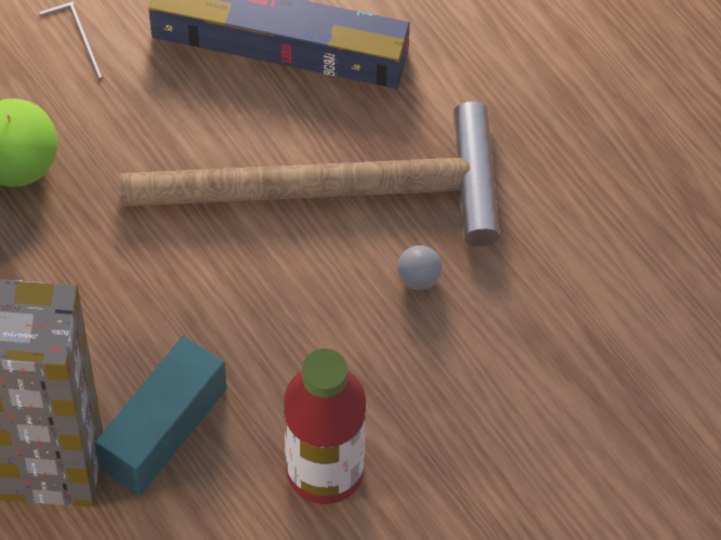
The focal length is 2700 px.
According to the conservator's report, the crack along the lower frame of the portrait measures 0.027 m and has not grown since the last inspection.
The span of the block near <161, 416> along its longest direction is 0.11 m.
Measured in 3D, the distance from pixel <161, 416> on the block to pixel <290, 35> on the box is 0.33 m.
